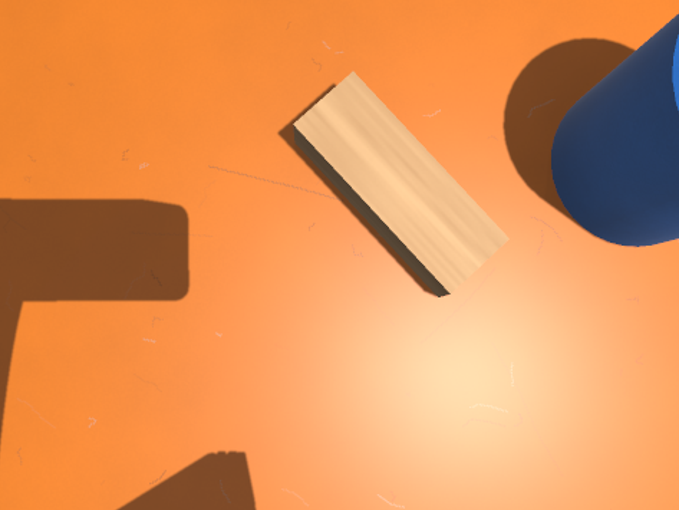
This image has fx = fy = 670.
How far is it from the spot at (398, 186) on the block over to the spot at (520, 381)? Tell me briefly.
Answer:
roughly 79 mm
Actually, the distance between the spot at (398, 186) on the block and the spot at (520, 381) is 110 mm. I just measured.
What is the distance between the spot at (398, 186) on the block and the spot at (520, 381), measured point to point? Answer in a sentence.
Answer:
I get 110 mm.
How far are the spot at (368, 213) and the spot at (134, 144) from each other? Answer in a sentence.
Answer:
It comes to 116 mm.
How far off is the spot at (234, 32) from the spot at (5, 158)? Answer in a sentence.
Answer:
It comes to 123 mm.
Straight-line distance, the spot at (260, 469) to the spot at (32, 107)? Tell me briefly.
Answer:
Straight line: 201 mm.
